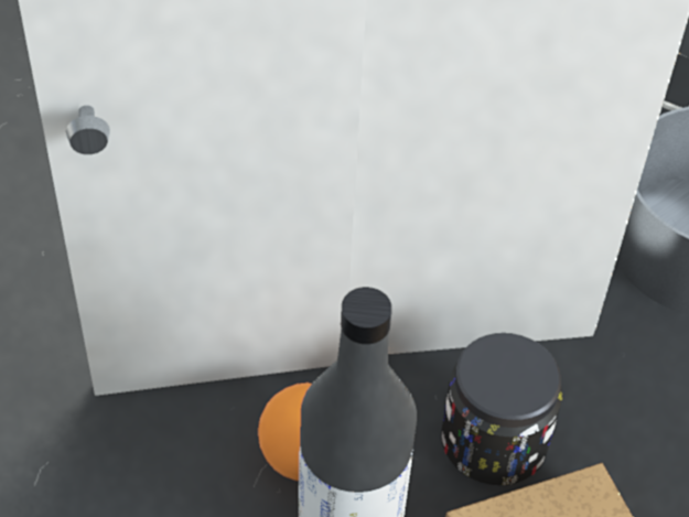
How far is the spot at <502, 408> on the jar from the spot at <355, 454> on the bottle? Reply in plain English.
The distance from the spot at <502, 408> on the jar to the spot at <355, 454> on the bottle is 0.177 meters.
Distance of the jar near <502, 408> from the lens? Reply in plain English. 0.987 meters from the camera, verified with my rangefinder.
Along the camera's viewing axis, the jar near <502, 408> is 0.987 meters out.
